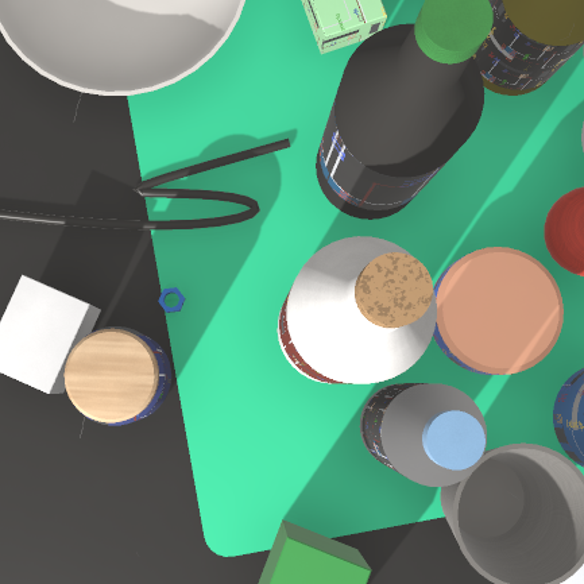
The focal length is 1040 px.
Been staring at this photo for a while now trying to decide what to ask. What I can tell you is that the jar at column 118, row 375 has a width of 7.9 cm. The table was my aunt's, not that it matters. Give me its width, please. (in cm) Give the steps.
Real size = 7.9 cm (your figure)
There's nothing to calculate: the width is 7.9 cm.
